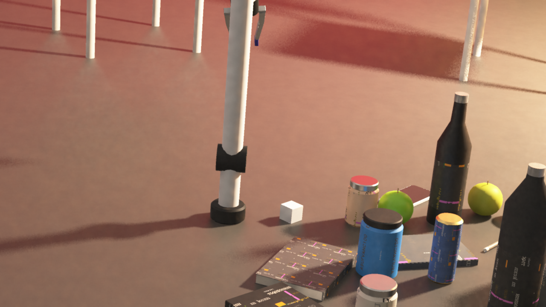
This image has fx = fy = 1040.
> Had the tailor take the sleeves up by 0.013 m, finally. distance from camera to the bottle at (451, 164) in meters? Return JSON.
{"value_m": 2.27}
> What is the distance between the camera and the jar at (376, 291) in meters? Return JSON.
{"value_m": 1.69}
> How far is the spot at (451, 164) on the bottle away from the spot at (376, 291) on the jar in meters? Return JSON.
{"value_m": 0.65}
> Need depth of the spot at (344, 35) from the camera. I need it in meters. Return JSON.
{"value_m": 3.99}
